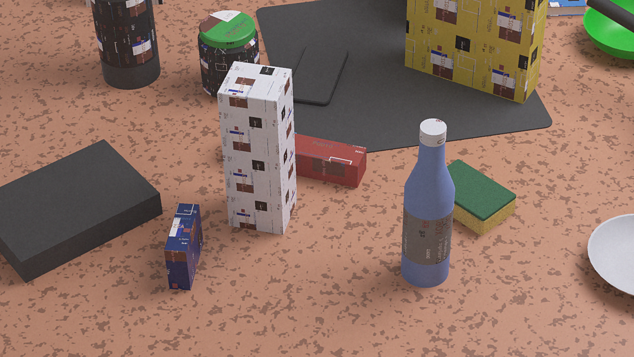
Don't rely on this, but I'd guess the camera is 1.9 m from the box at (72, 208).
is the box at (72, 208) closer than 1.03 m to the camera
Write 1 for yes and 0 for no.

0

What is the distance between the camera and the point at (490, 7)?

1.66 m.

